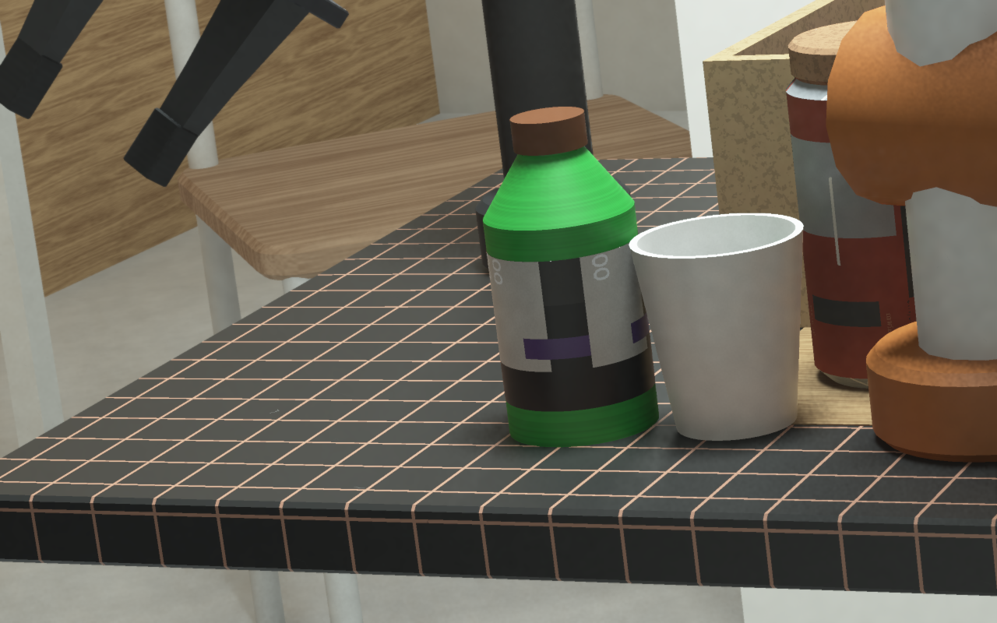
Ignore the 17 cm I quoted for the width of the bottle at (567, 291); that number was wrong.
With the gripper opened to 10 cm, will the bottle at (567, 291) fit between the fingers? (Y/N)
Y
